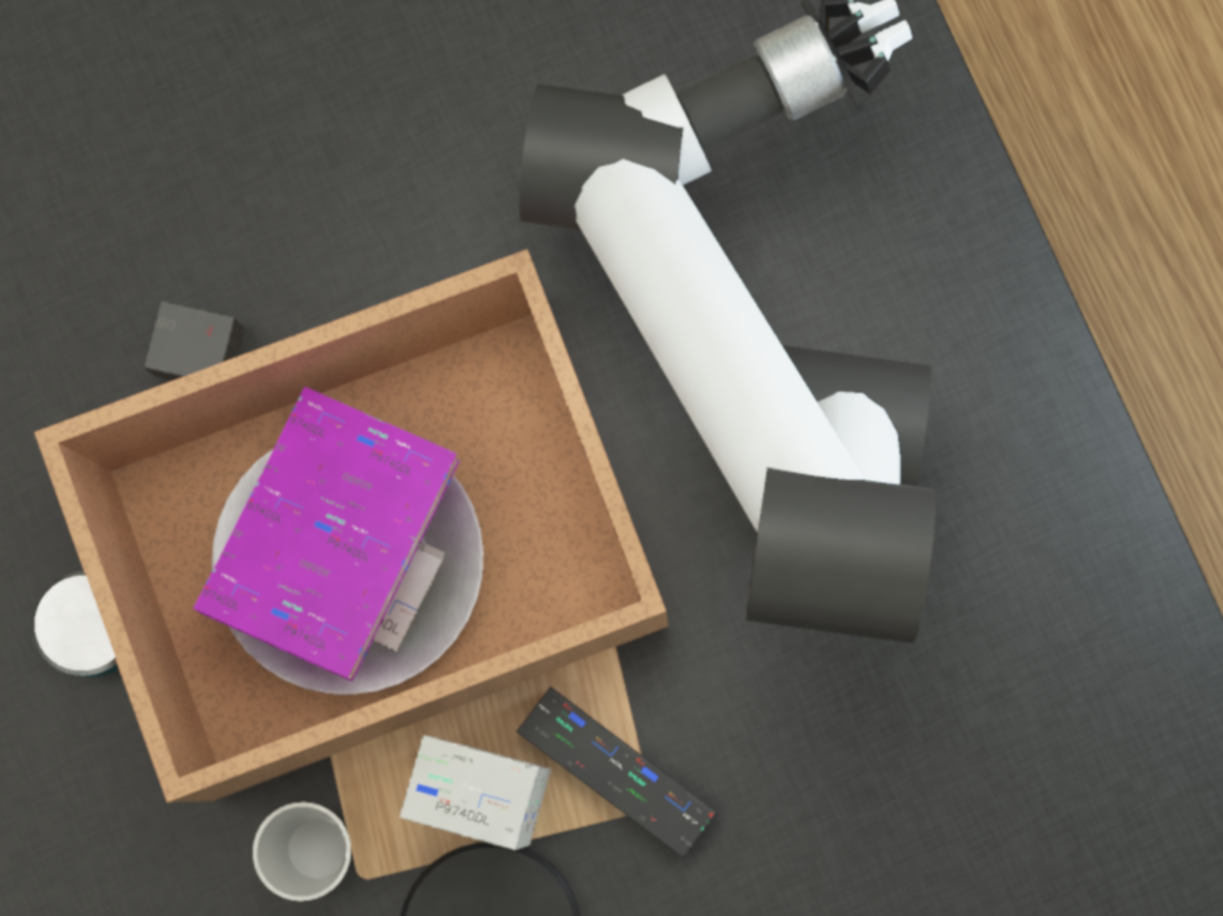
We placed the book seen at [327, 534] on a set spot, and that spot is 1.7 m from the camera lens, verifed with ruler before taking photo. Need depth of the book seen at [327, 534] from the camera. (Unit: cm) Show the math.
Depth = 170.0 cm (as stated)
No estimate is needed, so the answer is 170.0 cm.
